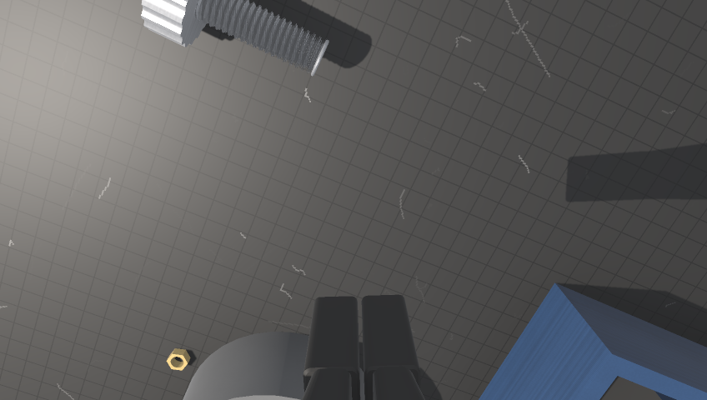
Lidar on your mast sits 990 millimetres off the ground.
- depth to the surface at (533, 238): 248 millimetres
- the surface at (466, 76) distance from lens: 222 millimetres
